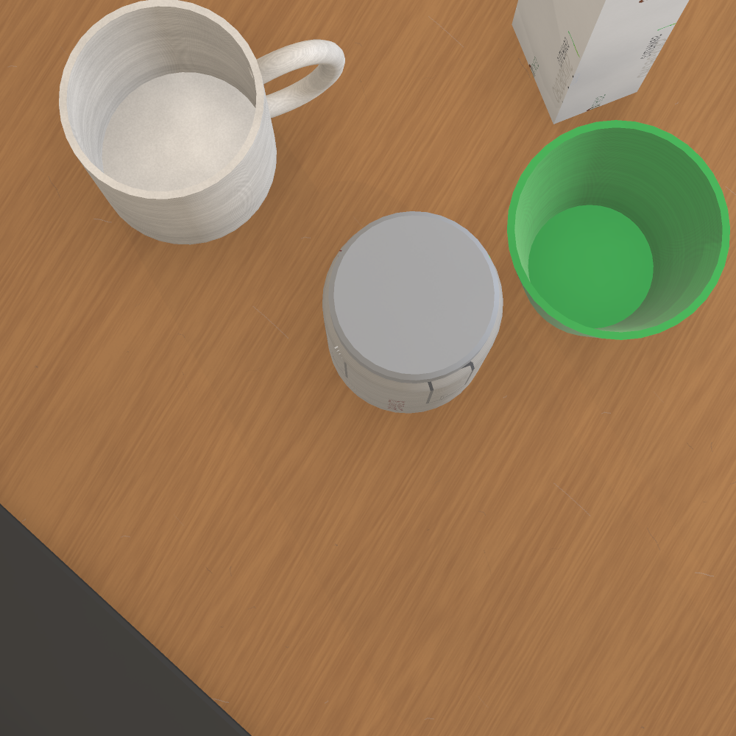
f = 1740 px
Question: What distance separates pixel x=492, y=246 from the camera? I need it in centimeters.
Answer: 76.7

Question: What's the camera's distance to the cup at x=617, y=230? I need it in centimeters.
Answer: 76.4

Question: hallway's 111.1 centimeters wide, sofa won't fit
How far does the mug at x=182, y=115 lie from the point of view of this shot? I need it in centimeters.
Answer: 77

